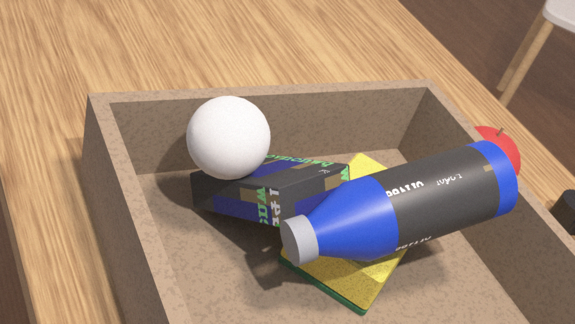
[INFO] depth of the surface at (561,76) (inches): 101.5
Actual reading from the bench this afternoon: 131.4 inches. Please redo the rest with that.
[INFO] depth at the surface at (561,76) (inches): 131.4
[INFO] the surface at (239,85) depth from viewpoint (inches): 32.8
